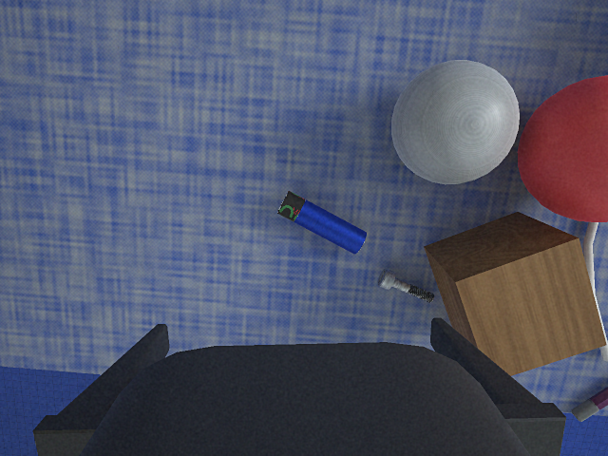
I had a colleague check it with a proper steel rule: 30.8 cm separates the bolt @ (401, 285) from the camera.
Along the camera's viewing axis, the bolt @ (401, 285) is 30.8 cm out.
